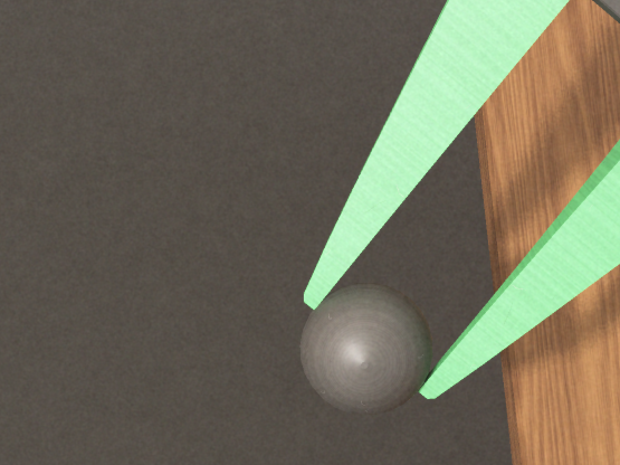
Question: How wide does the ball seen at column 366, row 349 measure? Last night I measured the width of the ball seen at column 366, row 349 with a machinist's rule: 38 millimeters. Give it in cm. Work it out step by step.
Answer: Real size: about 3.8 cm (given)
Answer: 3.8 cm
